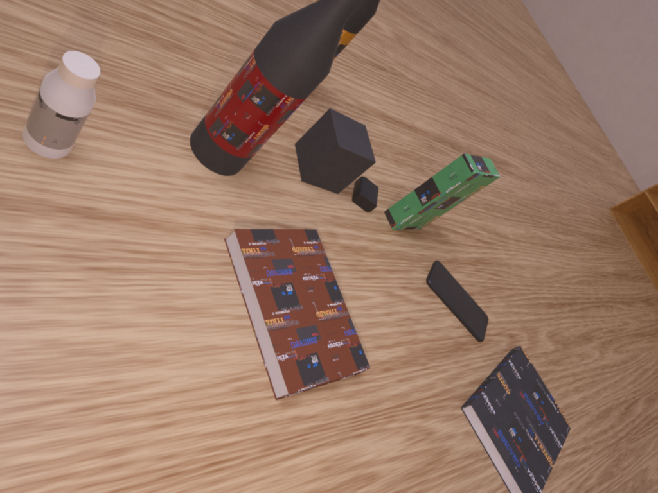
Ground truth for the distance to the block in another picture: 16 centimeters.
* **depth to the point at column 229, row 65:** 74.1 centimeters
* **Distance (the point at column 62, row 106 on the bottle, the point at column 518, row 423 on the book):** 72.9 centimeters
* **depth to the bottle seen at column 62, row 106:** 42.4 centimeters
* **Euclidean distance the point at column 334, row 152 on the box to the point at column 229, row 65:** 22.7 centimeters
